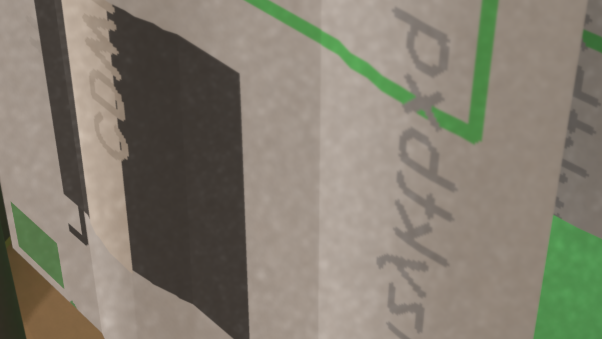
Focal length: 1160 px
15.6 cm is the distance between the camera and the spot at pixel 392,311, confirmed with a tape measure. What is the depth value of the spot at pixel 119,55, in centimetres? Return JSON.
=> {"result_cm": 18.9}
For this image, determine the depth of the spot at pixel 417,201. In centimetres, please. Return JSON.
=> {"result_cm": 14.2}
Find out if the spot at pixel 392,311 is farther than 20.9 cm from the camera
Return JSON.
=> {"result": false}
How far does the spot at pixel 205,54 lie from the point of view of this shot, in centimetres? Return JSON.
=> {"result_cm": 17.3}
